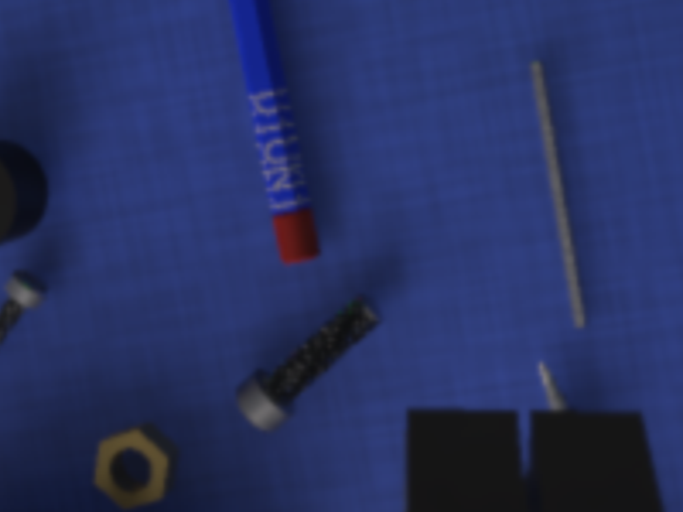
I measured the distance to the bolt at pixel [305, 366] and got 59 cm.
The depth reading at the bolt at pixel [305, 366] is 59 cm.
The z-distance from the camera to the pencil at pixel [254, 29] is 58.1 cm.
